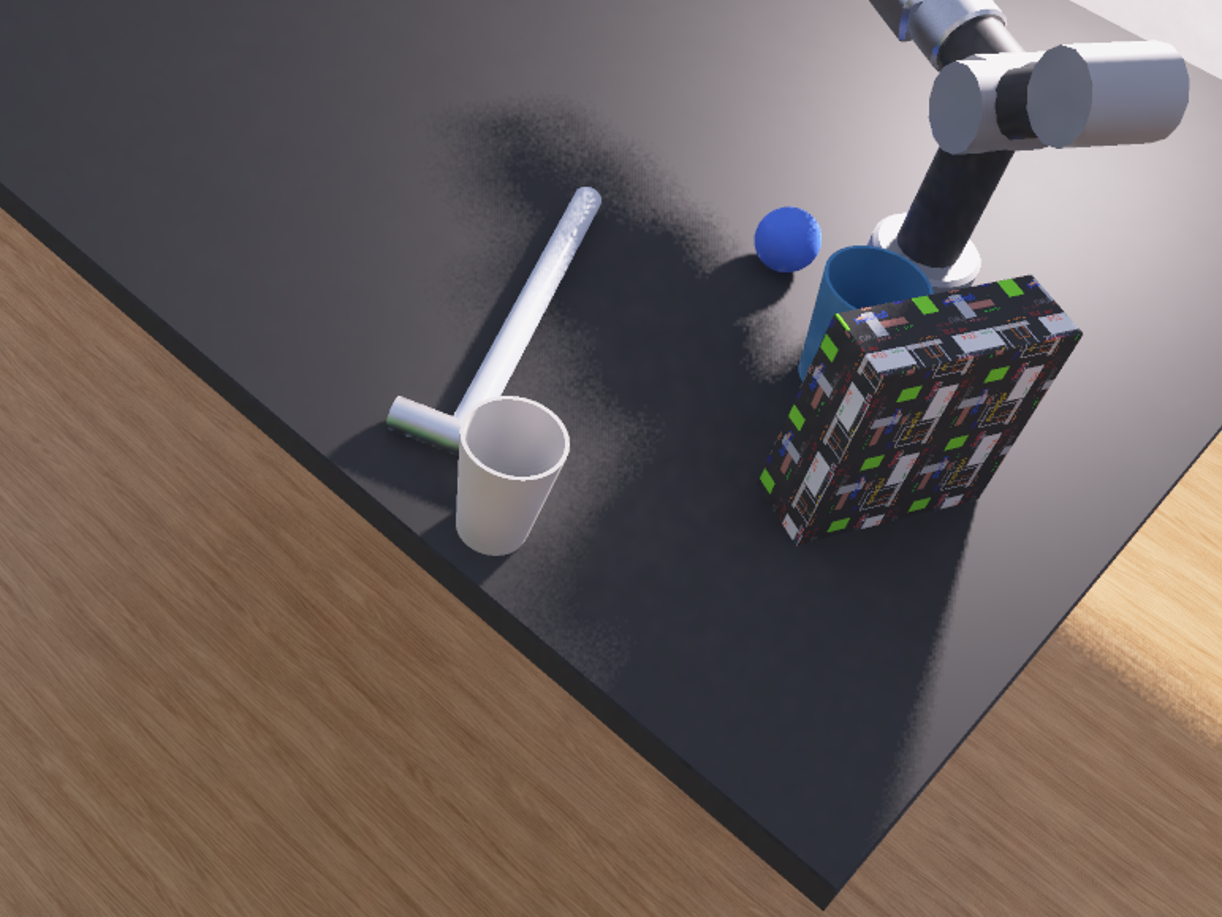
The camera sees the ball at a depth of 1.298 m.
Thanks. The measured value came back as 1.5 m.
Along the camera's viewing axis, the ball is 1.5 m out.
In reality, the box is 0.232 m wide.
